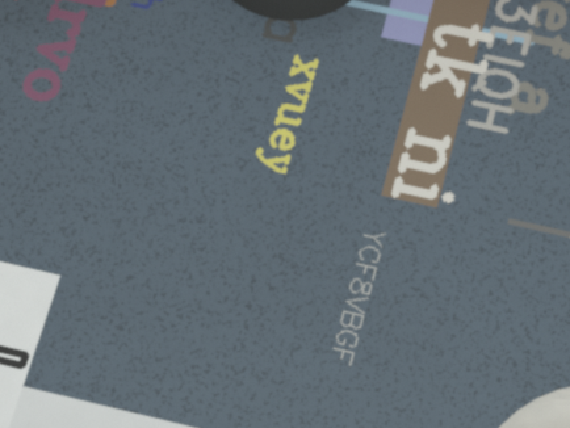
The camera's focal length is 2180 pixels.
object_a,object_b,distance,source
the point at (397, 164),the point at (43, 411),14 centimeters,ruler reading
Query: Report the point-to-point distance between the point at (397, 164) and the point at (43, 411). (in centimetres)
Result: From the point at (397, 164) to the point at (43, 411) it is 14 centimeters.
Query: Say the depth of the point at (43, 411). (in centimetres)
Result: Seen from the camera, the point at (43, 411) lies at a depth of 68 centimeters.
